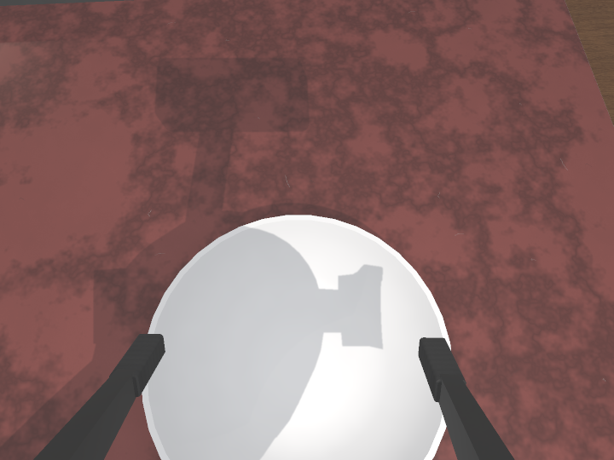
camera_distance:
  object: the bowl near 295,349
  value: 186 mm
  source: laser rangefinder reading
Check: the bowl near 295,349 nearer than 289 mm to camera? yes
